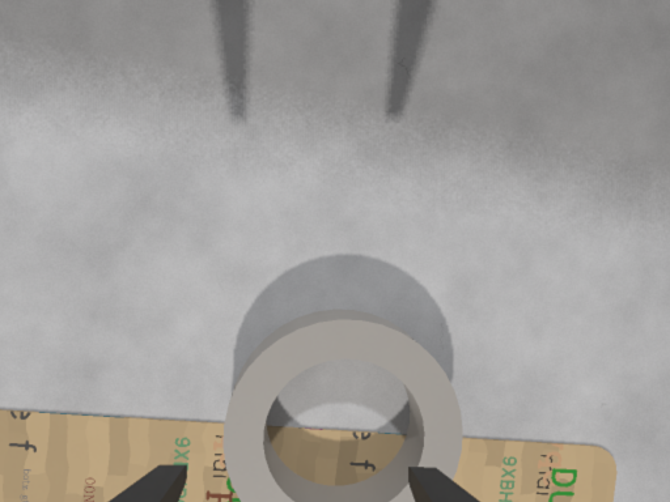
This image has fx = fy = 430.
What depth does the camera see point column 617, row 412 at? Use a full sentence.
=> Point column 617, row 412 has a depth from the camera of 24.5 centimeters.
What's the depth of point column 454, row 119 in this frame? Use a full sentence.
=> The distance between the lens and point column 454, row 119 is 22.4 centimeters.
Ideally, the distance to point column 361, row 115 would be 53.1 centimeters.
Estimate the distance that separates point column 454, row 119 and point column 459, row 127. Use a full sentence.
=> Point column 454, row 119 and point column 459, row 127 are 0.5 centimeters apart.
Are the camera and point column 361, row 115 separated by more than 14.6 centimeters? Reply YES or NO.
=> YES
